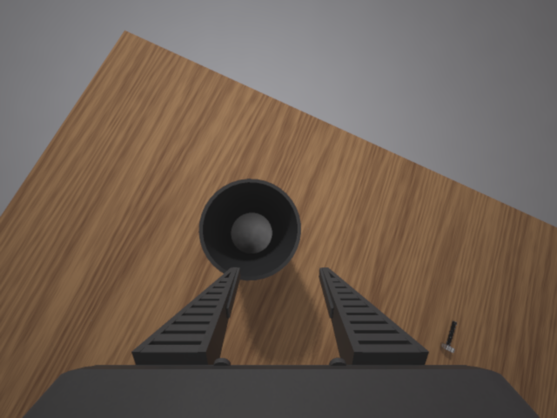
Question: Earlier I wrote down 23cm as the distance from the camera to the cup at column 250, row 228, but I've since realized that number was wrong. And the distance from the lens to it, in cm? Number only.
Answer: 27.4

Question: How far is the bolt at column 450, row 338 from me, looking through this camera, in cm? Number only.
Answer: 27.9

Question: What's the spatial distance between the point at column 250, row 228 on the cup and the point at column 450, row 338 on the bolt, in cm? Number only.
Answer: 29.1

